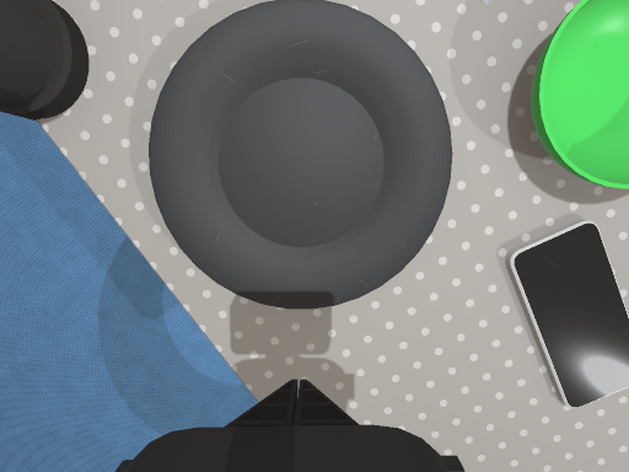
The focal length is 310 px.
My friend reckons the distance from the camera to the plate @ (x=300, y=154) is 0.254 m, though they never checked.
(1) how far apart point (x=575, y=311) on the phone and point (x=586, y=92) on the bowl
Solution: 0.174 m
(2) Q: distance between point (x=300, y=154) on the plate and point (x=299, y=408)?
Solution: 0.179 m
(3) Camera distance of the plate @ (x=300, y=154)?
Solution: 0.239 m
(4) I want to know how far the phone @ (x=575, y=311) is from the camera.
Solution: 0.254 m
